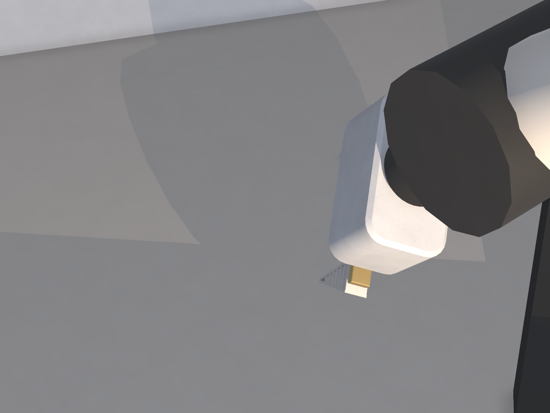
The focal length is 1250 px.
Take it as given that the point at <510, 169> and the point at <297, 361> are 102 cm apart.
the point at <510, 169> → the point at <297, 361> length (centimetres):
102
